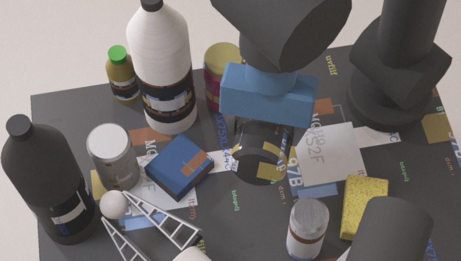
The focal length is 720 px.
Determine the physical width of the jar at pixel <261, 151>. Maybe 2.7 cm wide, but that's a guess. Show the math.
Distance from the camera ≈ 93.6 cm
Edge pixels: (232, 147), (288, 158)
Span in the image = √((288 − 232)² + (158 − 147)²) = 57 px
Physical span = distance from the camera × span in the image / focal length = 93.6 × 57 / 720 = 7.4 cm
